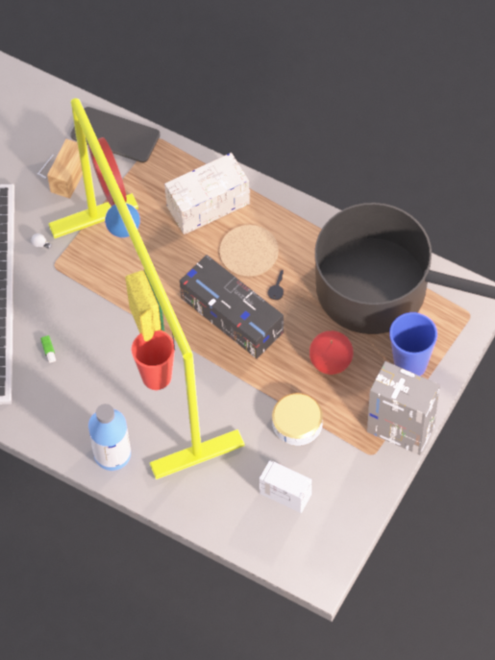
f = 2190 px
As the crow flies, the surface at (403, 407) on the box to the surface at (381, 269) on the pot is 0.37 m.
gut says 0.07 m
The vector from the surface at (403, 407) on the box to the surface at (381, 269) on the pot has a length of 0.37 m.
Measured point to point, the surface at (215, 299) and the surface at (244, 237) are 0.18 m apart.
